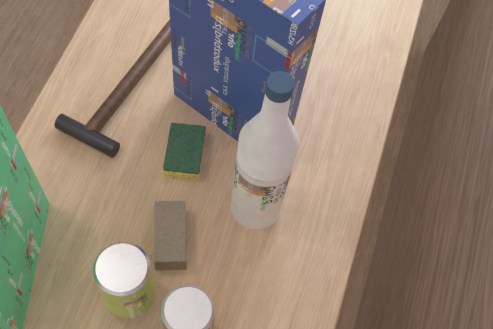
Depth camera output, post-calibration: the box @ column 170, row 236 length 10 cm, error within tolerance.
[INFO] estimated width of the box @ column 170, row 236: 4.5 cm
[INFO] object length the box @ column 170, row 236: 10 cm
